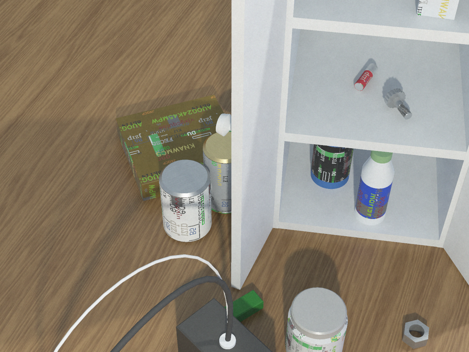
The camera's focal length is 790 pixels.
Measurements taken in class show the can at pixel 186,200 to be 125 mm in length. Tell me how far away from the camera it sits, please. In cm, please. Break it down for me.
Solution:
Physical size: about 12.5 cm, as given
Opposite edges: (184, 159), (186, 241)
Size in the image = sqrt((186 - 184)^2 + (241 - 159)^2) = 82 px
Distance = focal length * physical size / size in the image = 790 * 12.5 / 82 = 120.4 cm
